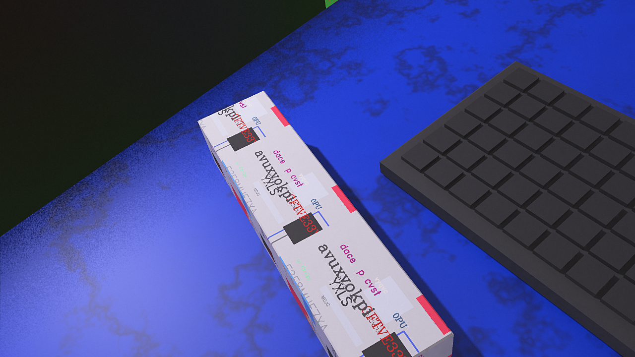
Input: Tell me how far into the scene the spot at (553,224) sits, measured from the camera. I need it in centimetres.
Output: 29.4 centimetres
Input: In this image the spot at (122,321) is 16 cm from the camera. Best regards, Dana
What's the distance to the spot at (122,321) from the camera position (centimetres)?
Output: 16 centimetres
